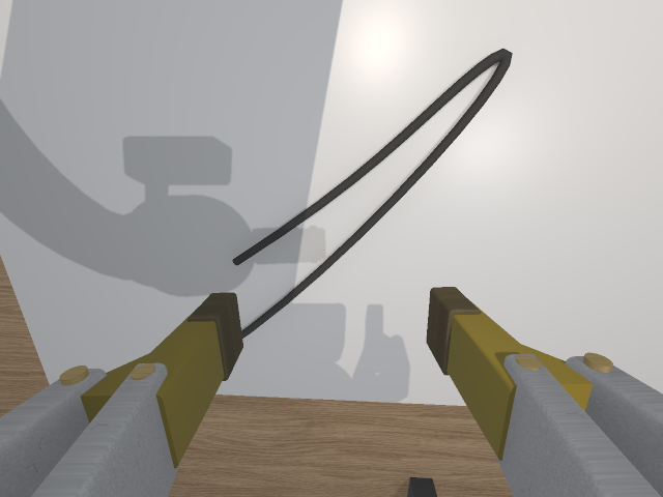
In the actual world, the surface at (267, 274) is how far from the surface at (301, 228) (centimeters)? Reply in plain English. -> A string stretched from the surface at (267, 274) to the surface at (301, 228) would measure 4.9 cm.
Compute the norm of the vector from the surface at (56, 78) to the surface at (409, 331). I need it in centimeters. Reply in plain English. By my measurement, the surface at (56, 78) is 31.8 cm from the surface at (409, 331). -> Going straight from the surface at (56, 78) to the surface at (409, 331) covers 31.8 cm.
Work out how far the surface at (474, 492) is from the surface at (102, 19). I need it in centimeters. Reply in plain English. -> Between the surface at (474, 492) and the surface at (102, 19), the distance is 181 cm.
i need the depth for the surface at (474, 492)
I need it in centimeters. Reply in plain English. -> The z-distance from the camera to the surface at (474, 492) is 124.6 cm.
